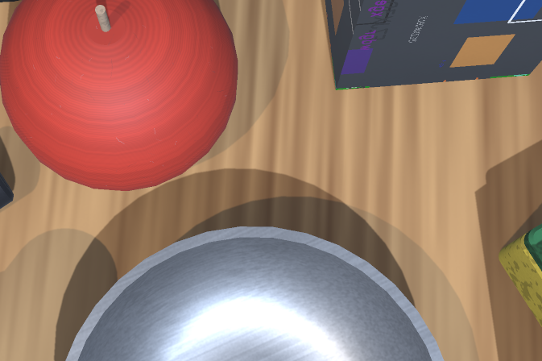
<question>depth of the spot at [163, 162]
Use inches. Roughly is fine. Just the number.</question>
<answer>9</answer>
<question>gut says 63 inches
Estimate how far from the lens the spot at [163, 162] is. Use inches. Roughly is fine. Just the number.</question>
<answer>9</answer>
